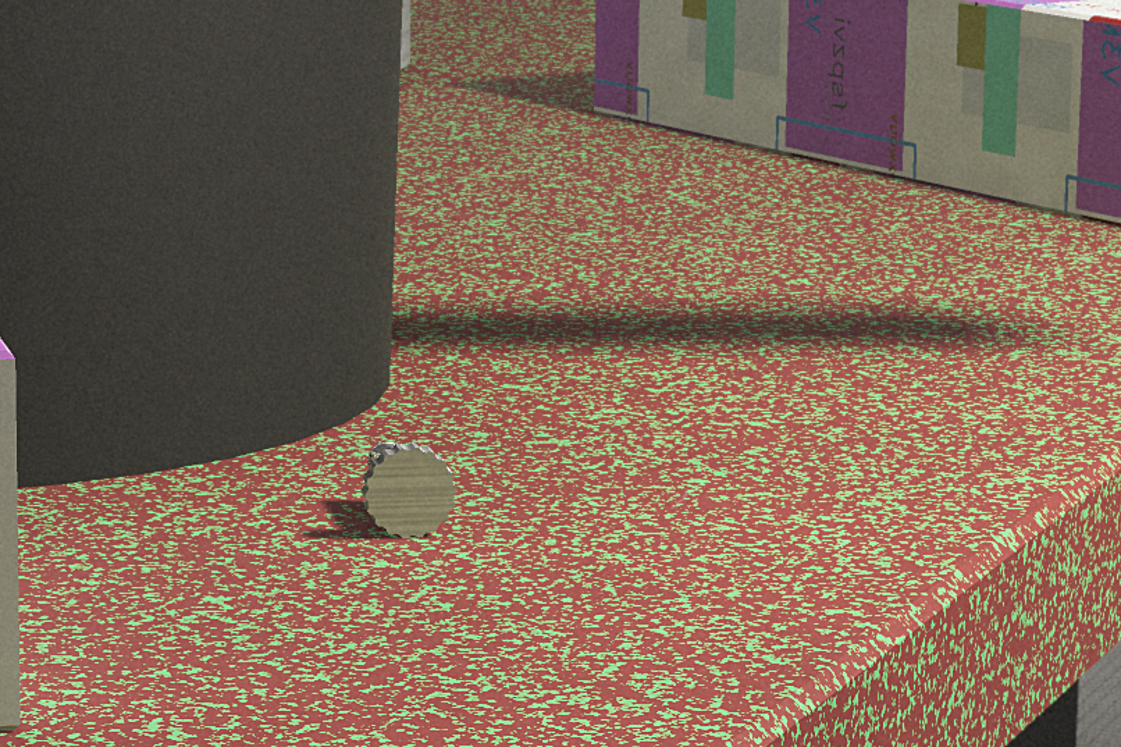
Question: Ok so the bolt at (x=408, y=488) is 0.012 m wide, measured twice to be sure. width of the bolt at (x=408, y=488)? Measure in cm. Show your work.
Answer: Real span ≈ 1.2 cm (from the question)
There's nothing to calculate: the width is 1.2 cm.
